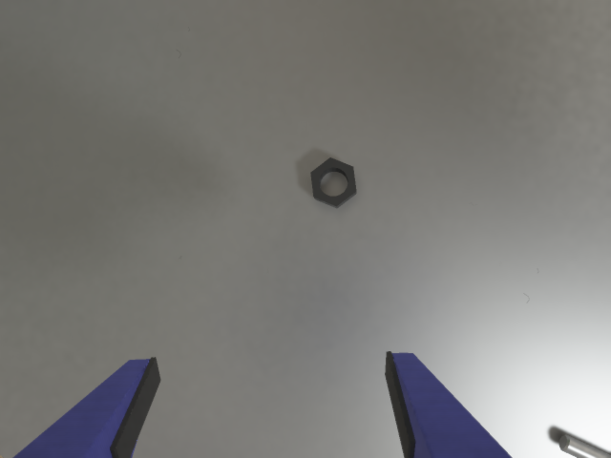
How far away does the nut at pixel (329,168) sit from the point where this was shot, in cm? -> That's 19.7cm.
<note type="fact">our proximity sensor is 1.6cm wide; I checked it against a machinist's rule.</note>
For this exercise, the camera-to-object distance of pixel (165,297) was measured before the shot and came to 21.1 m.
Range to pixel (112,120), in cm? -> 21.8cm or so.
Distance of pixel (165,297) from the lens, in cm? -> About 21.1cm, going by the photo. Is 21.1 m a typo?
